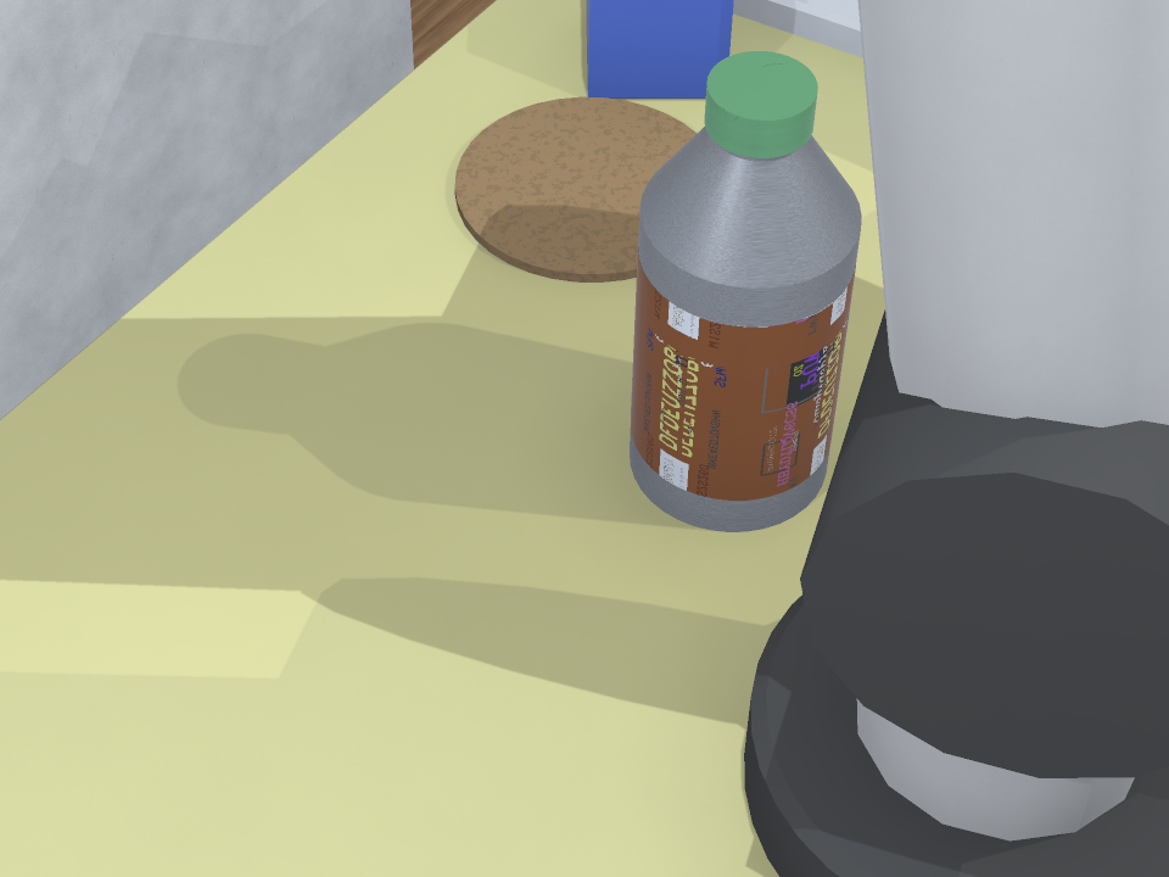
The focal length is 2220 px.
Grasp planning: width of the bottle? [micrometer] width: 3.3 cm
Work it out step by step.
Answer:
True size ≈ 3.3 cm, as given
There's nothing to calculate: the width is 3.3 cm.
